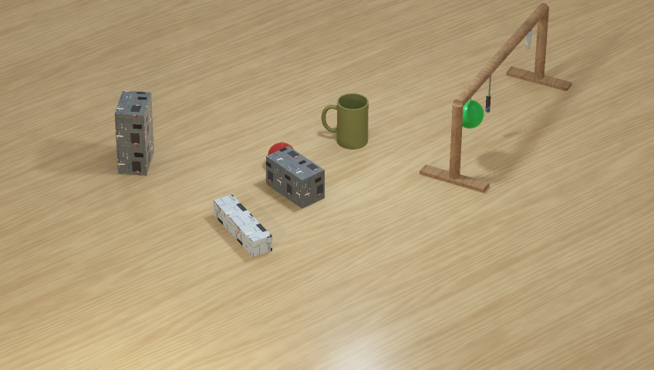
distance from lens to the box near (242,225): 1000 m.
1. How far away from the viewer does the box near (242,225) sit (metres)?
That 1000 m doesn't fit this picture. I'd estimate 4.68 m.
